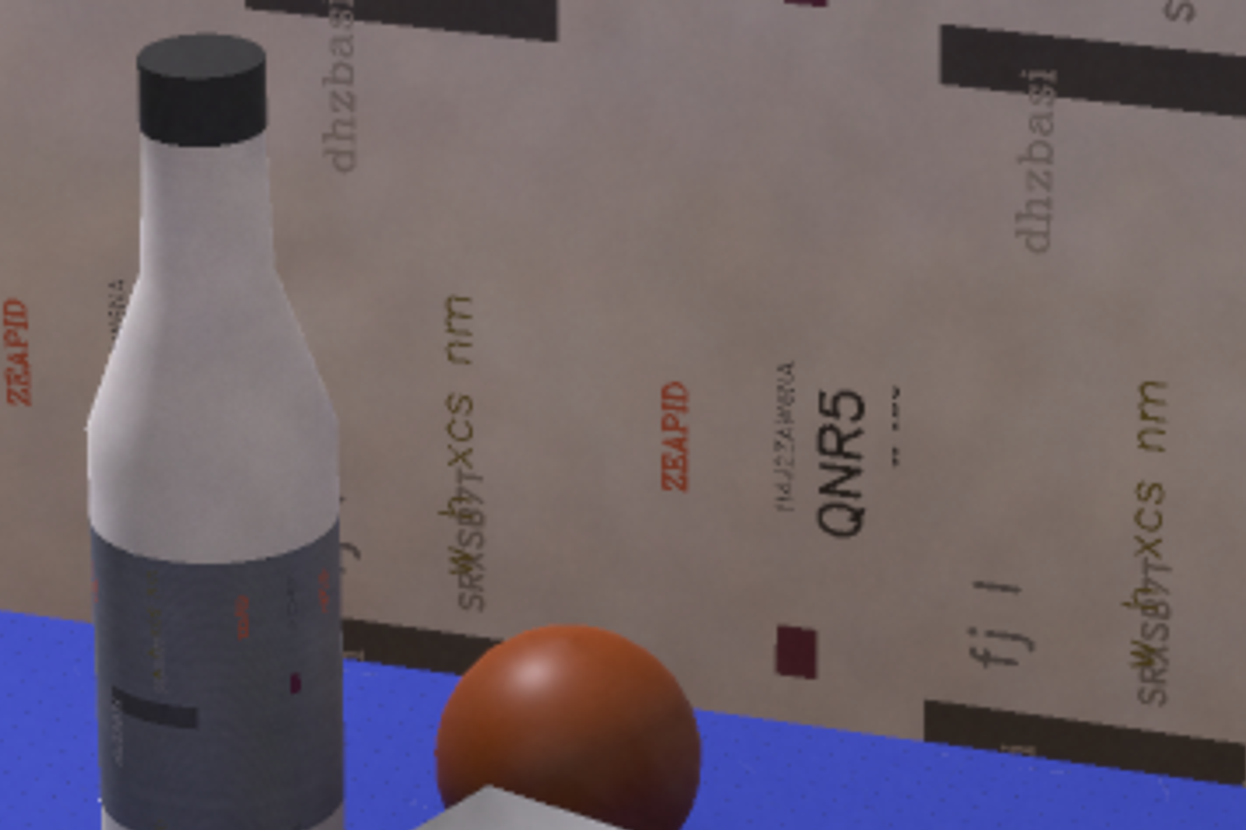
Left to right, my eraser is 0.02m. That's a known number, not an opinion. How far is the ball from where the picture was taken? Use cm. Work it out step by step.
Real size ≈ 6.3 cm
Opposite edges: (445, 705), (697, 745)
Size in pixels = √((697 - 445)² + (745 - 705)²) = 255 px
Focal length ≈ 6770 px
Depth = focal length × real size / size in pixels = 6770 × 6.3 / 255 = 167.3 cm
